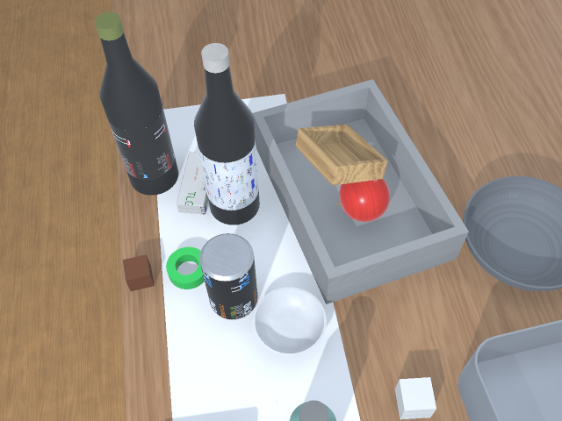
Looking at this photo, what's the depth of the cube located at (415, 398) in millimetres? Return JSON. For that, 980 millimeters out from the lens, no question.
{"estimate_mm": 980}

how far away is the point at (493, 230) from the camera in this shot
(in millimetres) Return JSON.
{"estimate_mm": 1199}

